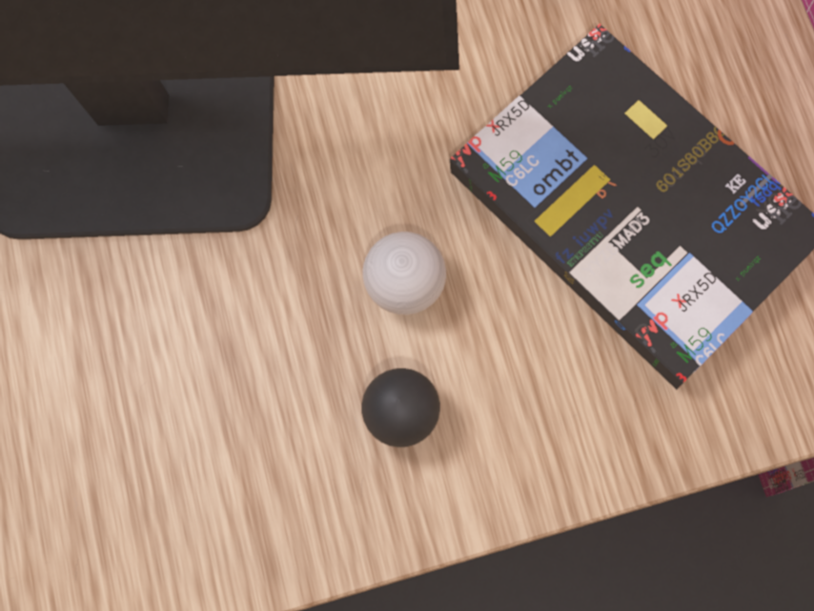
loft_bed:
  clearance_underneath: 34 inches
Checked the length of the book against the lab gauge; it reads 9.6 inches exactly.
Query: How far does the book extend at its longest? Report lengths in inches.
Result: It's 9.6 inches long.
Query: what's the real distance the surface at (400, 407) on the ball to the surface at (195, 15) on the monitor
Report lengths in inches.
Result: I get 11.6 inches.
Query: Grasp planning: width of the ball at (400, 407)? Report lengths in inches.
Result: 2.2 inches wide.
